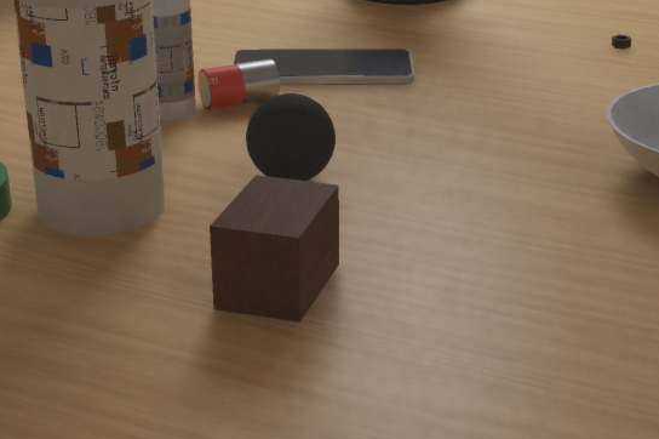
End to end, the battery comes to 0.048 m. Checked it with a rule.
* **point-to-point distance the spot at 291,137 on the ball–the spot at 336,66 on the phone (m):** 0.192
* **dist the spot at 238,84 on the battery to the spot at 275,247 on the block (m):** 0.257
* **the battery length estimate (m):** 0.048
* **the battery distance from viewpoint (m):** 0.799
